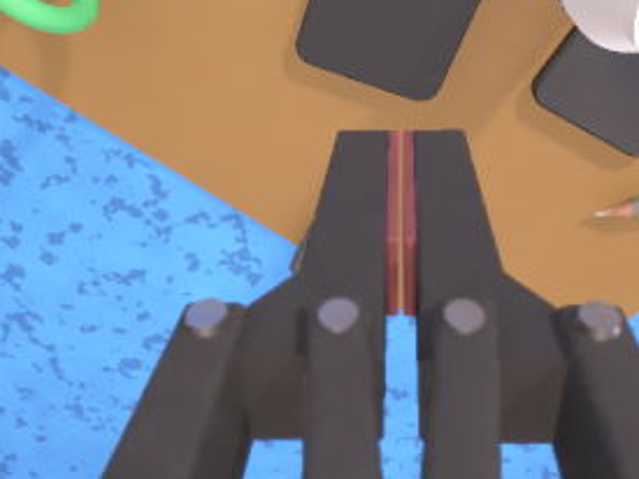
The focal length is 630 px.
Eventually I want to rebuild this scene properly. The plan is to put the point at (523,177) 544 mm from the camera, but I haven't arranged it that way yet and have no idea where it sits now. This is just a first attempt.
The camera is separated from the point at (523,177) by 321 mm.
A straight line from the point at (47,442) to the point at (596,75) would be 443 mm long.
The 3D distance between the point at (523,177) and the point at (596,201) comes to 42 mm.
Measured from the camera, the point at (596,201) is 325 mm away.
